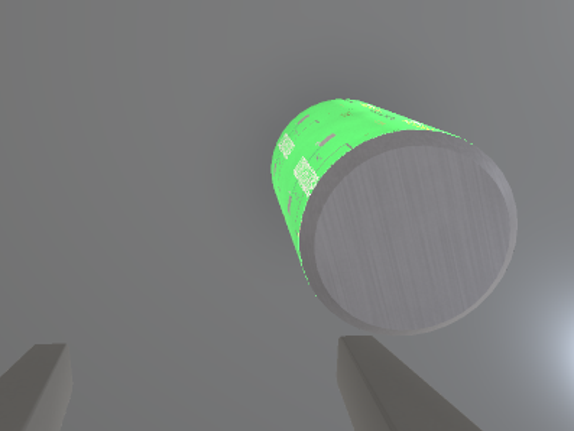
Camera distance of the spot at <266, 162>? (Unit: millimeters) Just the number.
295
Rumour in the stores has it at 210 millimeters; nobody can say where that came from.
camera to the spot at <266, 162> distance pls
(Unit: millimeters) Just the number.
295
